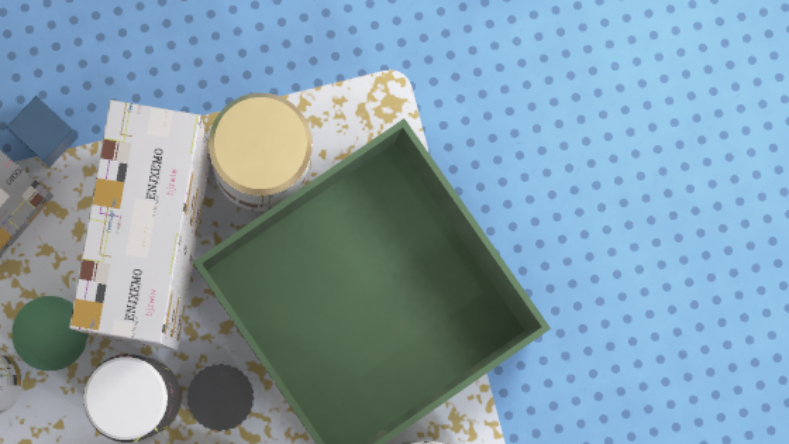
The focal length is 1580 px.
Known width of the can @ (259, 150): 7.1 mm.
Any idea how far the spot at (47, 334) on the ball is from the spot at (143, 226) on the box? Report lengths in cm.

17.3 cm

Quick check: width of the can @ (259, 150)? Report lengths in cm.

About 7.1 cm, going by the photo. Is 7.1 mm a typo?

